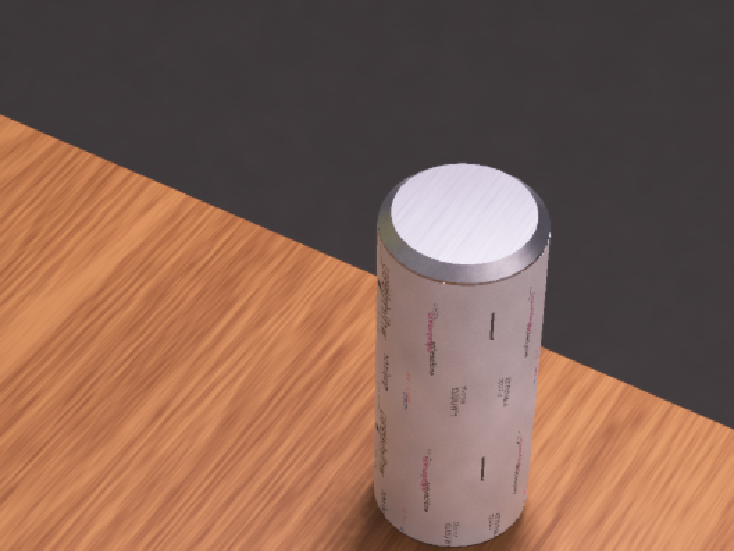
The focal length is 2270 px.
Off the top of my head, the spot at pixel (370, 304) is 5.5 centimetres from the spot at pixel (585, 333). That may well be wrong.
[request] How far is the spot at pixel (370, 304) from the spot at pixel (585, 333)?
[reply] 97.9 centimetres.
